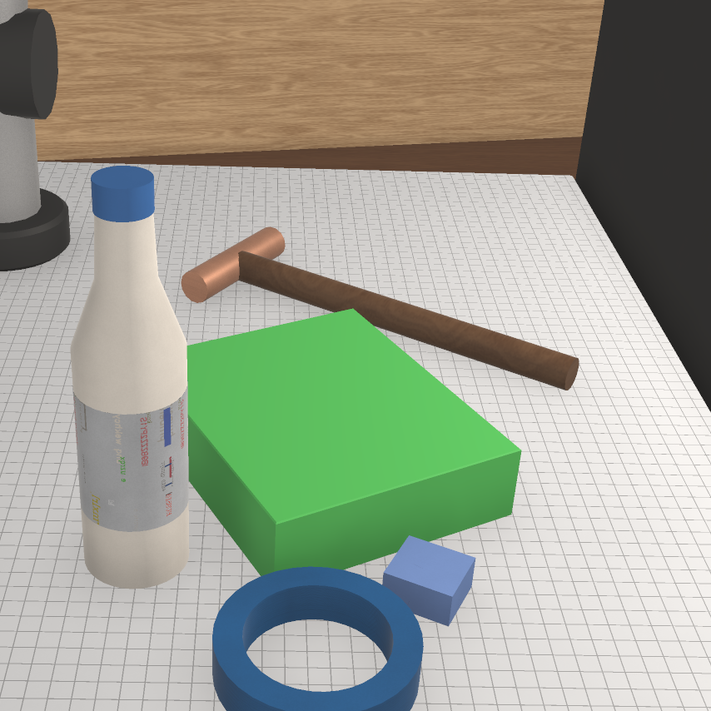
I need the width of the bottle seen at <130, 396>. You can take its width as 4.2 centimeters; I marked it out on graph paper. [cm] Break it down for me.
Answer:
Real span ≈ 4.2 cm (your figure)
Answer: 4.2 cm
